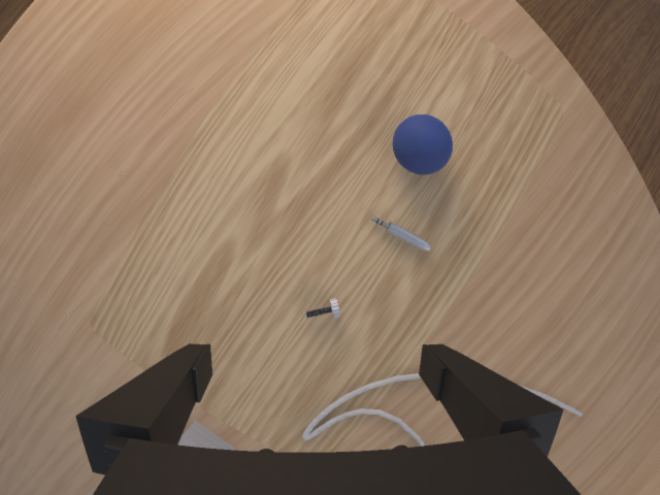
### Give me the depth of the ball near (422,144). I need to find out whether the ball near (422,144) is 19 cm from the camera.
Approximately 23 cm

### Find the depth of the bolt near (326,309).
Approximately 26.9 cm

